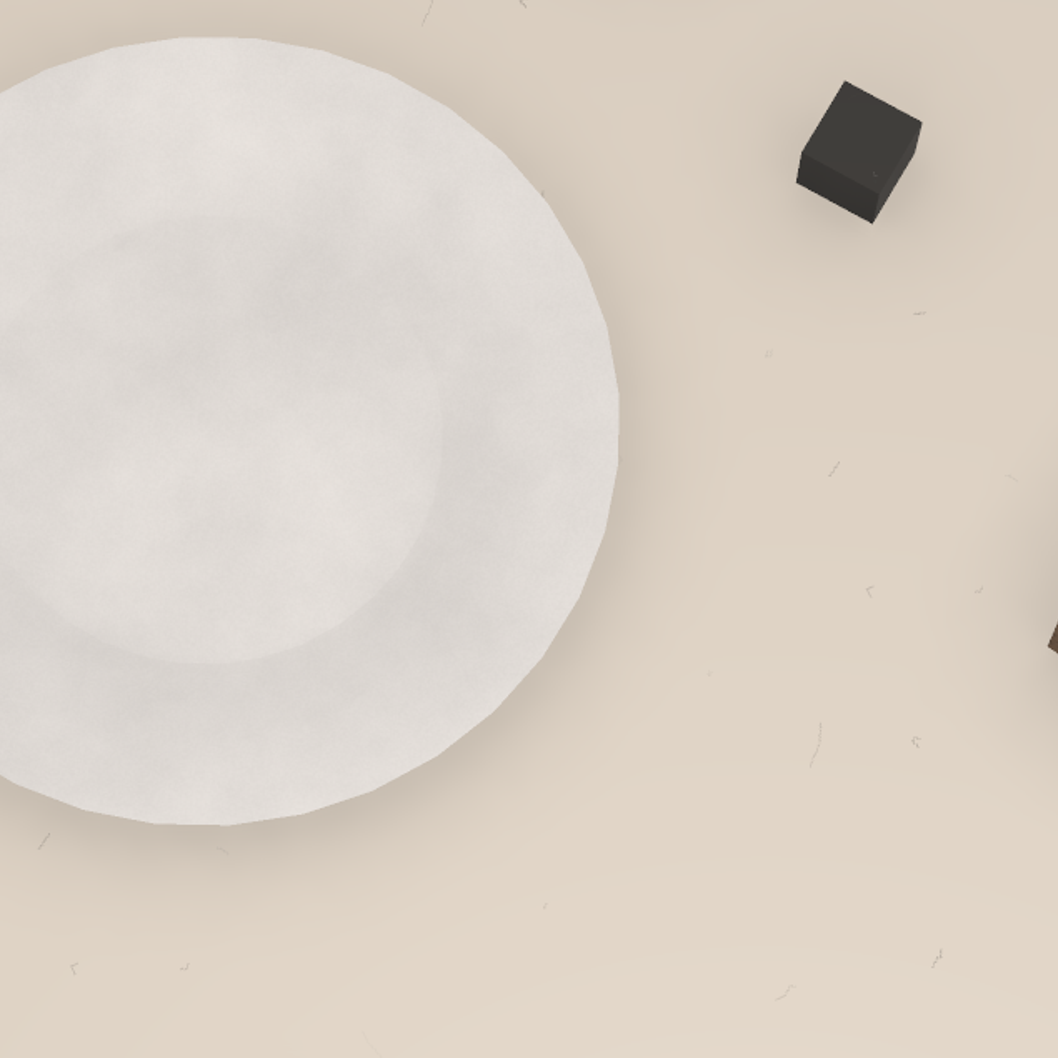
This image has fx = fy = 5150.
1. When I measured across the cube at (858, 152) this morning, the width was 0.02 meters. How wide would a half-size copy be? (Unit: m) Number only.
0.01
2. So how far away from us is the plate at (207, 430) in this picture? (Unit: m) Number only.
1.07
